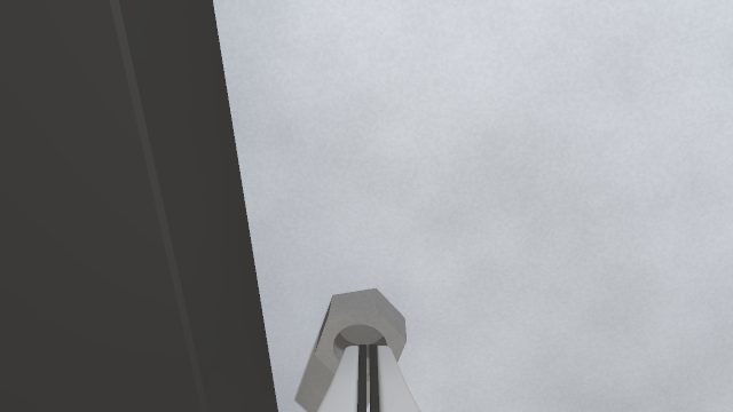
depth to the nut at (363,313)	10.5 cm.
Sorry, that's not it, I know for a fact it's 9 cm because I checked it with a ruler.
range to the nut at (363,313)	9 cm.
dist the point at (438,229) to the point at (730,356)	7.1 cm.
